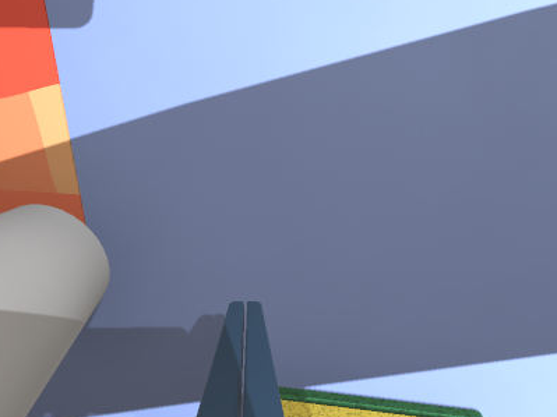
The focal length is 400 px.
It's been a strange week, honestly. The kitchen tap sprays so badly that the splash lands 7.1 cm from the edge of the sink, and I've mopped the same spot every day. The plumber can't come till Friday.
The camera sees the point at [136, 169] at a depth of 14 cm.
